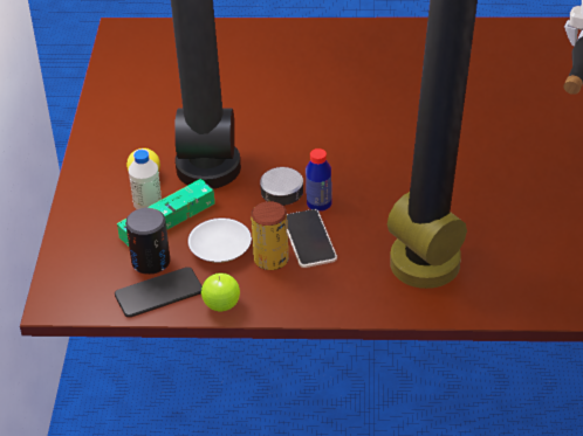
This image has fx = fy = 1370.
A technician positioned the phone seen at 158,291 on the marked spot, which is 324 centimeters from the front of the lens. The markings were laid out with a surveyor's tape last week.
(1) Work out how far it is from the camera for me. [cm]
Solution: 324 centimeters
